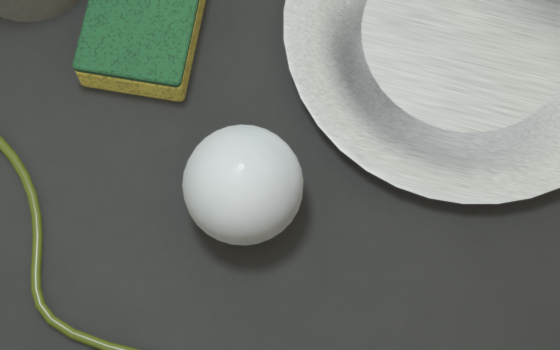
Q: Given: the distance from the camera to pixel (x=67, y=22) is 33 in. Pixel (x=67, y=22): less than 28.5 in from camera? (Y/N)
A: N
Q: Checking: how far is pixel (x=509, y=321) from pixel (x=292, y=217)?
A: 7.1 in
